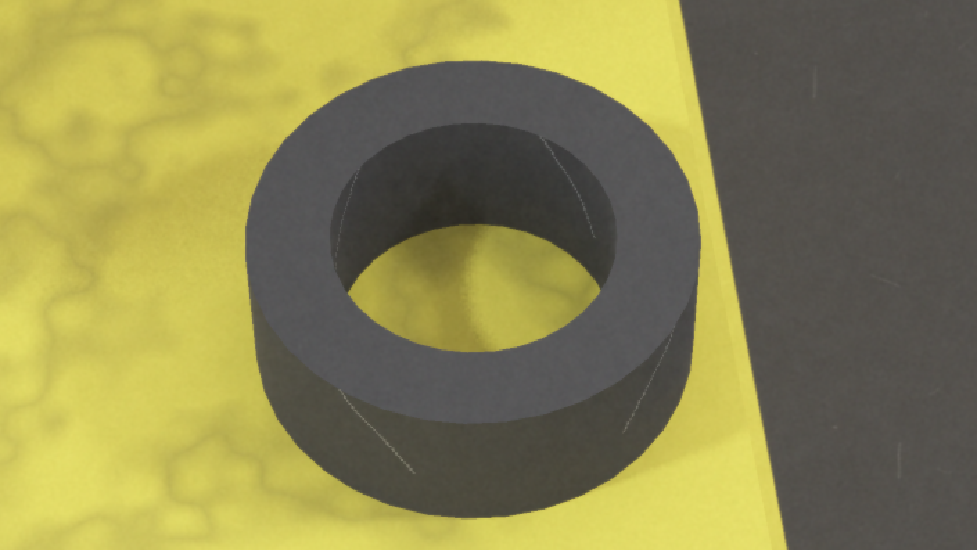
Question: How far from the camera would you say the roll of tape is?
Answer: 38.8 centimeters

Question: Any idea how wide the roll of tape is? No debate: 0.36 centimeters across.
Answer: That 0.36 centimeters doesn't fit this picture. I'd estimate 4.9 centimeters.

